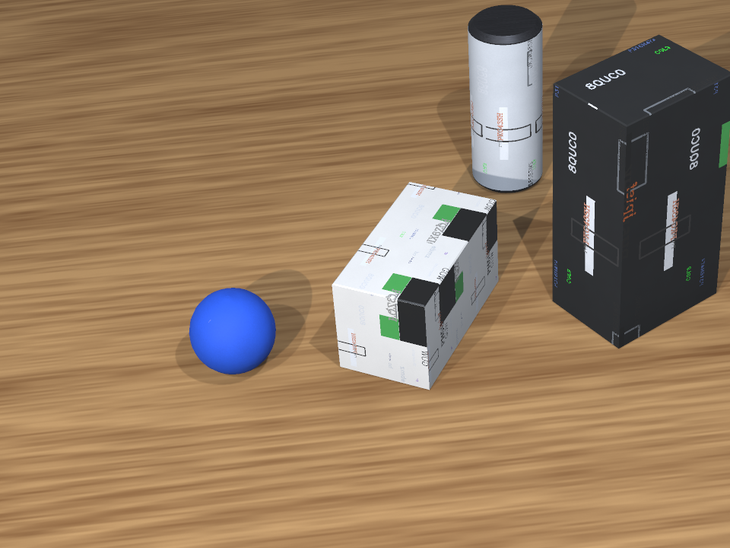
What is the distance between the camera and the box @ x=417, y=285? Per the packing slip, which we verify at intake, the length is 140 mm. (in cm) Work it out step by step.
Real size = 14.0 cm (as stated)
Edges: (359, 371), (470, 195)
Apparent size = sqrt((470 - 359)**2 + (371 - 195)**2) = 208 px
Focal length ~ 1630 px
Distance = focal length * real size / apparent size = 1630 * 14.0 / 208 = 109.7 cm
